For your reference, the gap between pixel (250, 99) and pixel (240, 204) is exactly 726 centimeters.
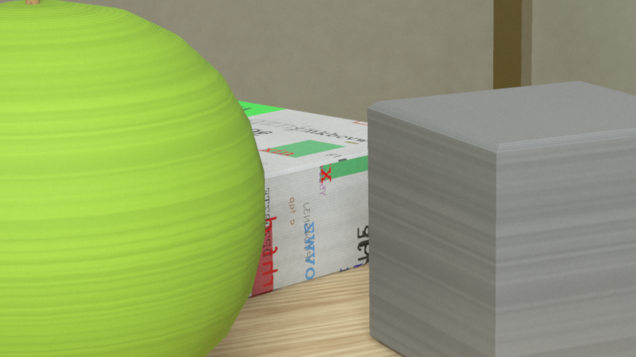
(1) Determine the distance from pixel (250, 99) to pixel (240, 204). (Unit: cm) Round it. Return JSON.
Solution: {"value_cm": 726}
